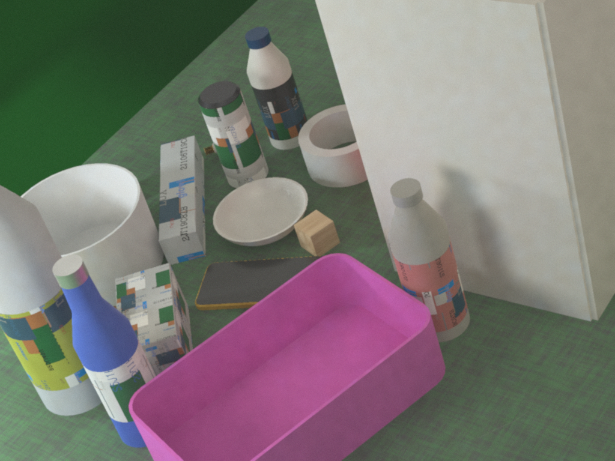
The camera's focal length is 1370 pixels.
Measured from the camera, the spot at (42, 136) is 1.97 metres away.
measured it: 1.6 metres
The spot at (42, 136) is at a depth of 1.6 metres.
